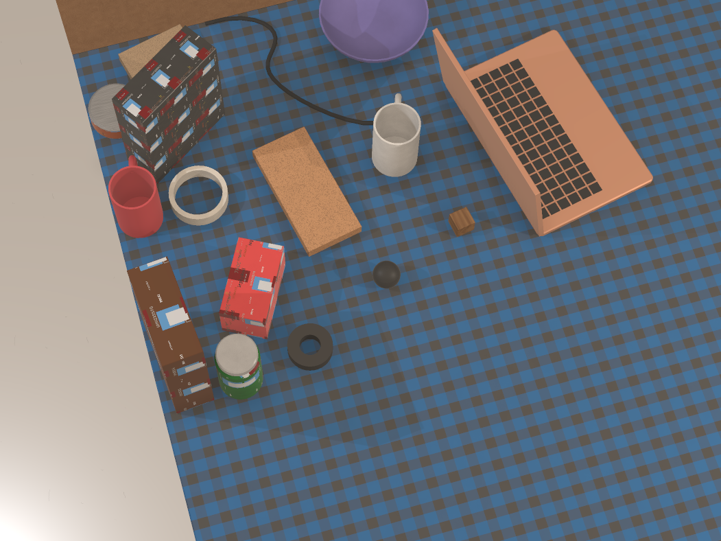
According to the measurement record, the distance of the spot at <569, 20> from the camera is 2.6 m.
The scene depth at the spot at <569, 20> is 2.6 m.
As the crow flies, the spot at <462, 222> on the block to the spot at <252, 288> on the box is 0.3 m.
